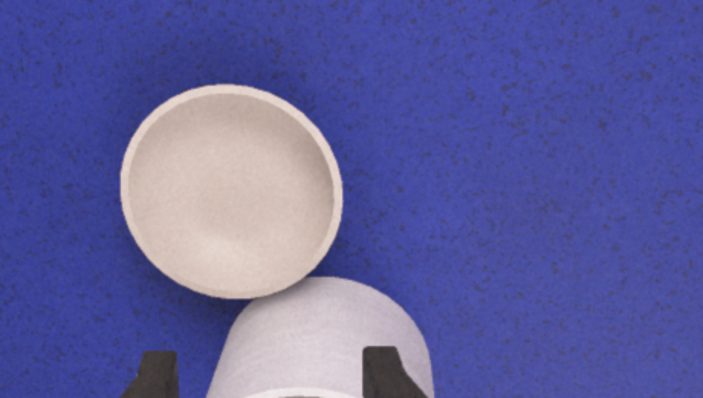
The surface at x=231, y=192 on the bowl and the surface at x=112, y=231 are 0.056 m apart.
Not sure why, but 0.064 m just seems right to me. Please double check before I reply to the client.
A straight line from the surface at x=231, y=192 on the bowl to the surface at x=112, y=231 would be 0.056 m long.
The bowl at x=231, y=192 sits 0.328 m from the camera.
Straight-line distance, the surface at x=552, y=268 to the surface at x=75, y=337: 0.202 m.
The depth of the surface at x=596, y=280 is 0.34 m.
